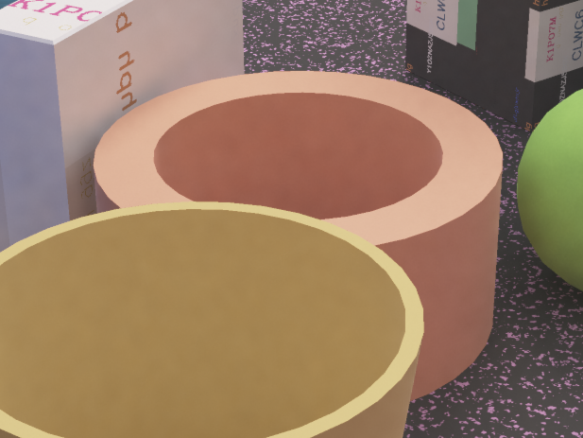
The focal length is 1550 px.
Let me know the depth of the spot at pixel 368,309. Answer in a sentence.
It's about 28 cm away.
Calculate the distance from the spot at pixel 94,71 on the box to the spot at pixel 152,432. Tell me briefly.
roughly 13.8 cm
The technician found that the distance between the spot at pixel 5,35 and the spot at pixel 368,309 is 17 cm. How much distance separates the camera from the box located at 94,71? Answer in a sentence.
The camera is 42.7 cm from the box located at 94,71.
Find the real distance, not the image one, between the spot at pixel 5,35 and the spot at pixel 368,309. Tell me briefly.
17 cm
